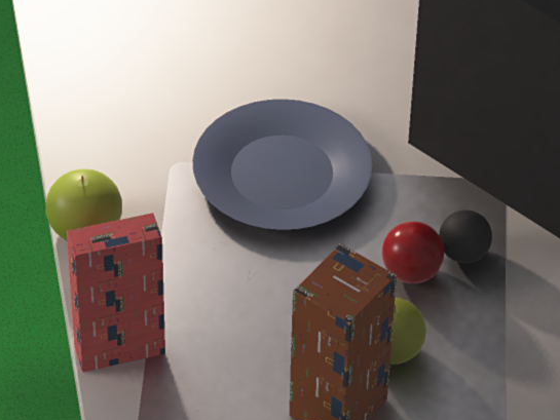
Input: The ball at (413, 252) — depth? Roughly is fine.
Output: 2.7 m
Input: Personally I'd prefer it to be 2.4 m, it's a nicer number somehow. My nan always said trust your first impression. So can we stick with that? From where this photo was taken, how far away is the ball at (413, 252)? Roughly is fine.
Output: 2.7 m
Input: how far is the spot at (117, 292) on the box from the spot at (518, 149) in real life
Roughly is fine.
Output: 0.5 m
